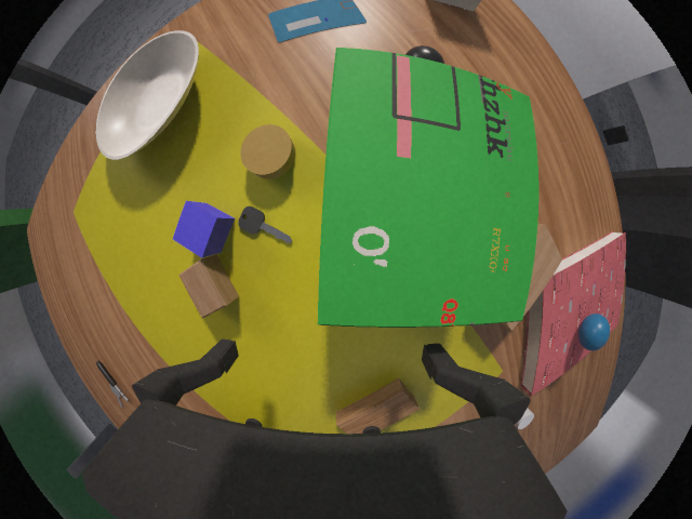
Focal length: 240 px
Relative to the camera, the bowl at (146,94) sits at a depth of 14 centimetres.
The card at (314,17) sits 14 centimetres from the camera.
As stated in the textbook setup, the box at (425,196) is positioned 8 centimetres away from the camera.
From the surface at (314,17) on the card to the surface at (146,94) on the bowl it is 19 centimetres.
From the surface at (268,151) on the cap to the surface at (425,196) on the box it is 12 centimetres.
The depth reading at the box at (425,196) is 8 centimetres.
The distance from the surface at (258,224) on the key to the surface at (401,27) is 23 centimetres.
